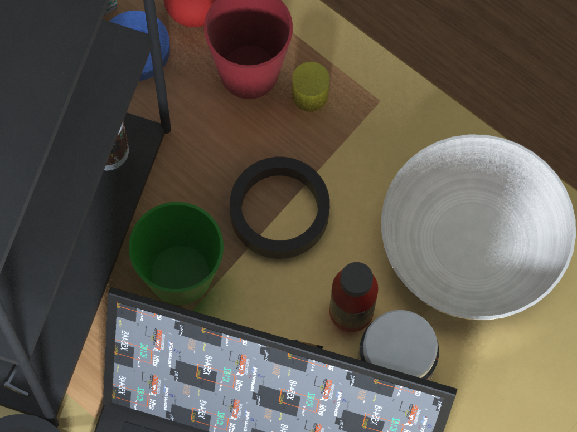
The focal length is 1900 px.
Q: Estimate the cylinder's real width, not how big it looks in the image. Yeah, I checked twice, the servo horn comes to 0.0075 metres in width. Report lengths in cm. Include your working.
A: Distance from the camera ≈ 189.1 cm
Opposite edges: (292, 86), (328, 86)
Apparent size = 328 − 292 = 36 px
Physical size = distance from the camera × apparent size / focal length = 189.1 × 36 / 1900 = 3.6 cm
